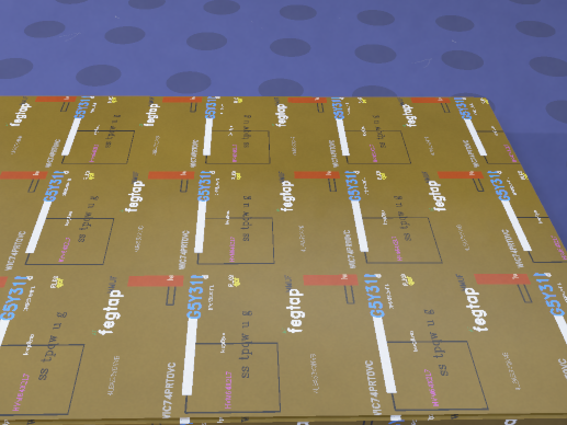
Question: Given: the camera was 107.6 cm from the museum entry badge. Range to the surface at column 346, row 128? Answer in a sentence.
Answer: Seen from the camera, the surface at column 346, row 128 lies at a depth of 27.7 cm.

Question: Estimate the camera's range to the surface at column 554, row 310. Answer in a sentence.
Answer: The distance between the lens and the surface at column 554, row 310 is 20.2 cm.

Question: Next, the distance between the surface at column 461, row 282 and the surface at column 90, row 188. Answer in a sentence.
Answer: Measured point to point, the surface at column 461, row 282 and the surface at column 90, row 188 are 13.5 cm apart.

